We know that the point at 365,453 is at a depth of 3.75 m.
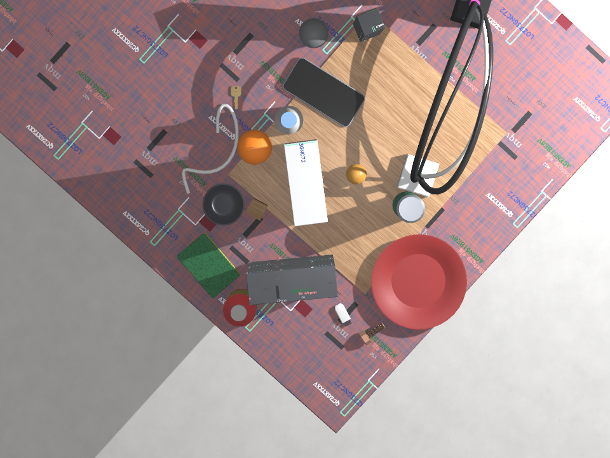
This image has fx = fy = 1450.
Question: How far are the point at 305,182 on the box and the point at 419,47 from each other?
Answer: 0.4 m

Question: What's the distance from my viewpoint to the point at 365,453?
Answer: 3.75 m

